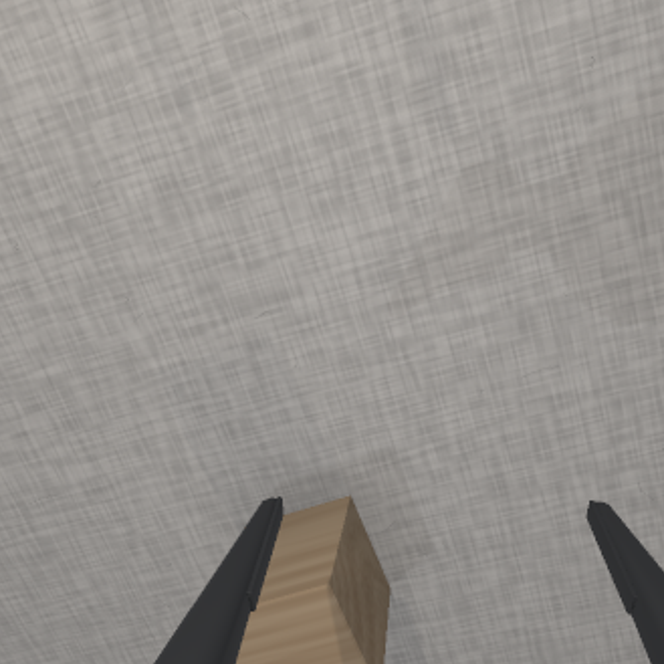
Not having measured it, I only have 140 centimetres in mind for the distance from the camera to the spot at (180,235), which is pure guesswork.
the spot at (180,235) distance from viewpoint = 22.2 centimetres
